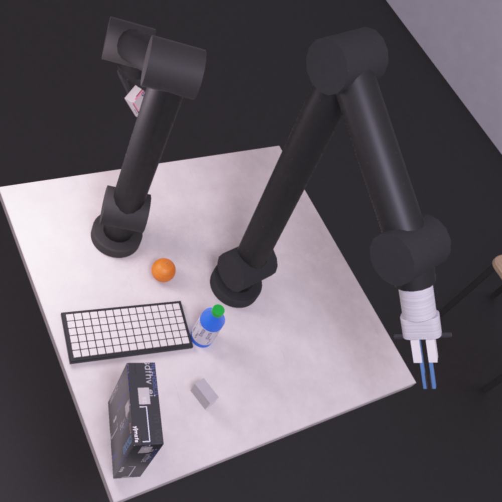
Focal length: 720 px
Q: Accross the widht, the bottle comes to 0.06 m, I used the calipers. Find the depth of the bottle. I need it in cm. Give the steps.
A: Actual size ~ 6.0 cm (your figure)
Edge pixels: (198, 318), (219, 331)
Size in pixels = sqrt((219 - 198)**2 + (331 - 318)**2) = 25 px
Distance from the camera = focal length * actual size / size in pixels = 720 * 6.0 / 25 = 172.8 cm
